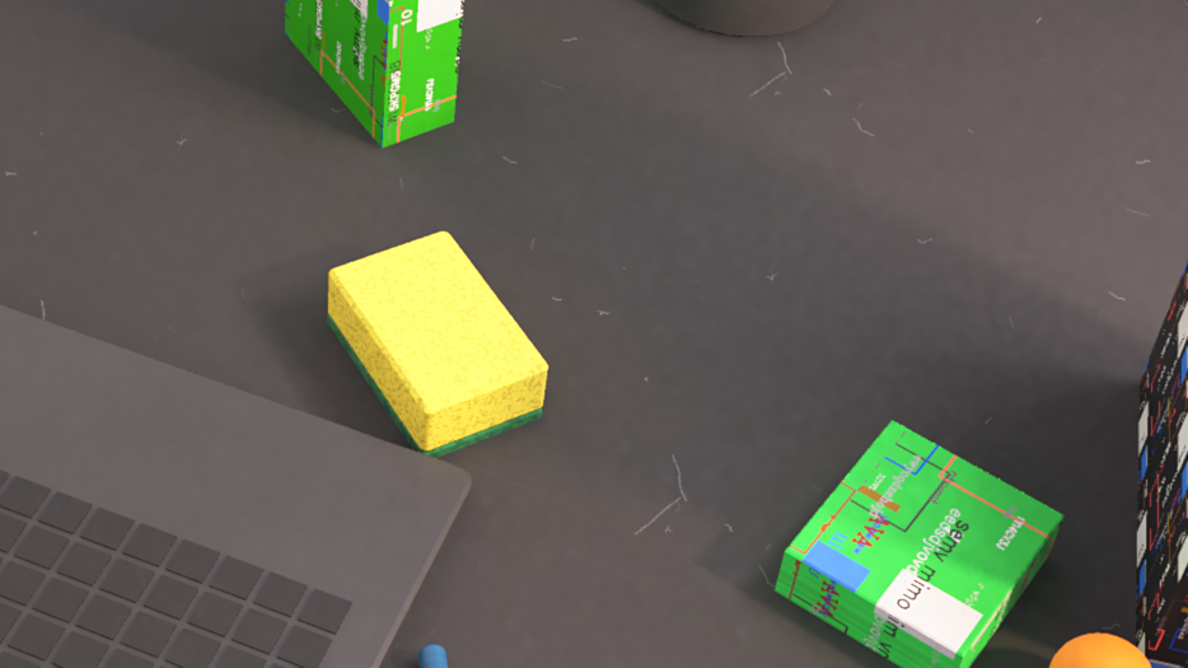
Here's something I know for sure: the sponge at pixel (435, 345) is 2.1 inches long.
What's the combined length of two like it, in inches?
4.2 inches
